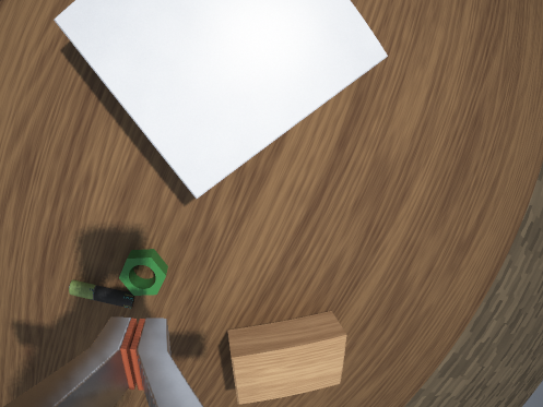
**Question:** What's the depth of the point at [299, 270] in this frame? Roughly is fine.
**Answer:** approximately 0.21 metres

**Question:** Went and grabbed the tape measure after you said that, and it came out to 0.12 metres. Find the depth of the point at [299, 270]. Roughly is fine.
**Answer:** 0.12 metres

